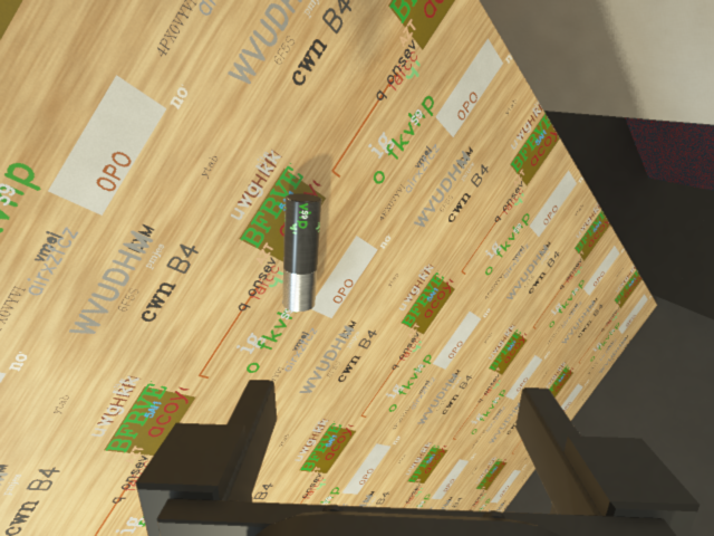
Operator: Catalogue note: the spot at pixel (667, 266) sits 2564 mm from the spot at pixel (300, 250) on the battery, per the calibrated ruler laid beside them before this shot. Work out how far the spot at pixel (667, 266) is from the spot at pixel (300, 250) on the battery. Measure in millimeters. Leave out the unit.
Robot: 2564
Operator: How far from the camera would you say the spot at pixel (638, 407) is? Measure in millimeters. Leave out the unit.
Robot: 544
